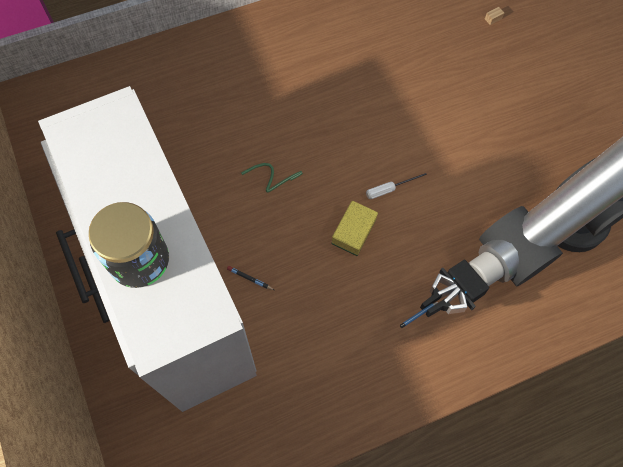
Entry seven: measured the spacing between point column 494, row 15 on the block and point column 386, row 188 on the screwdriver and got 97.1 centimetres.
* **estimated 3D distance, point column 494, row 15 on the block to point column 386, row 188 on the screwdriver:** 97.1 centimetres
